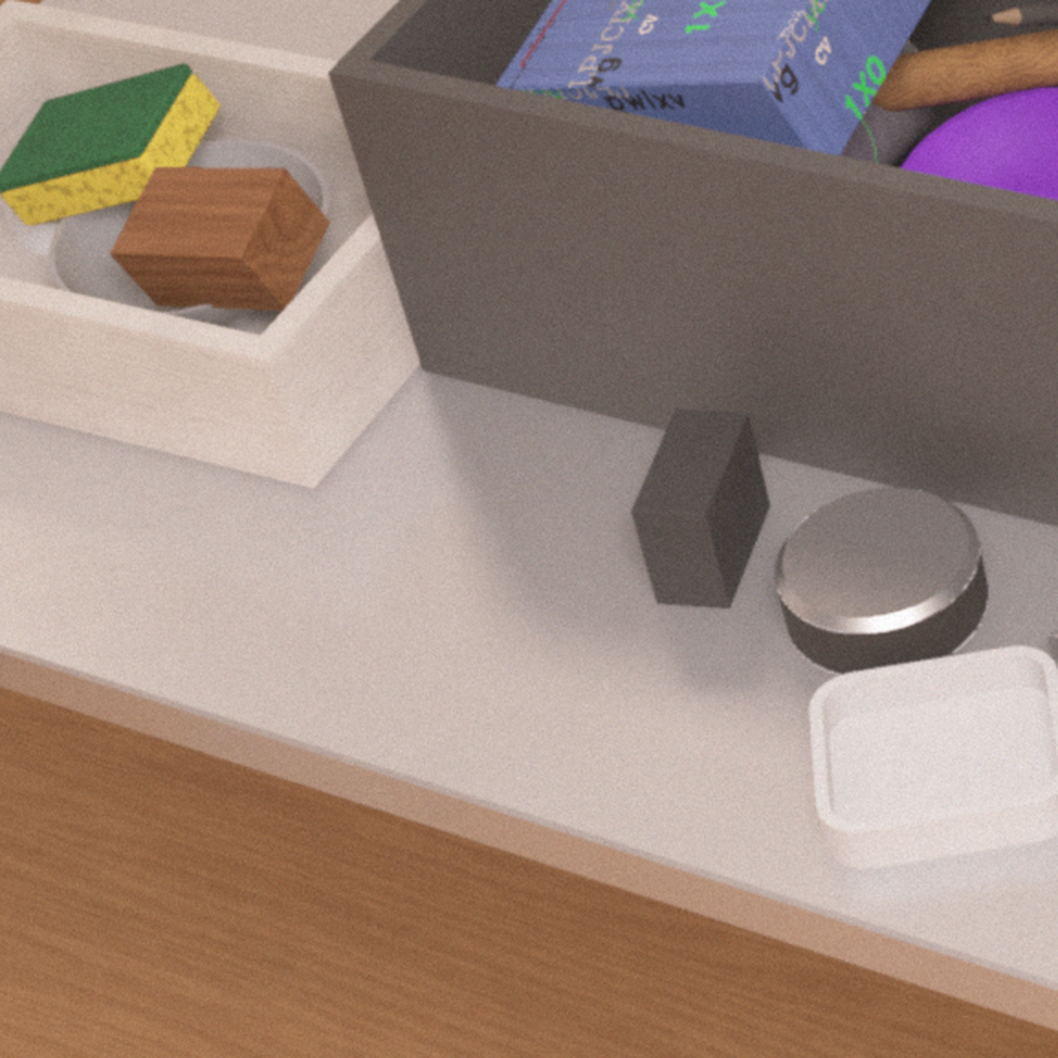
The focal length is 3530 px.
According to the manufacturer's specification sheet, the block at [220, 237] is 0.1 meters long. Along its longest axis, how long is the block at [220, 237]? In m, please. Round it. From what you told me, 0.1 meters.
